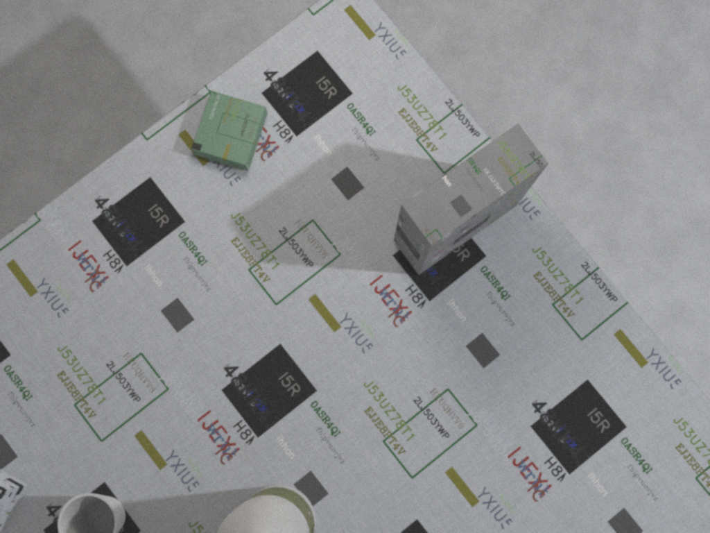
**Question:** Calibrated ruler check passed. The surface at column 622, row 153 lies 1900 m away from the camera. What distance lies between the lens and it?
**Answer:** I think there's been a mix-up: it looks like 1898 millimetres, not 1900 m.

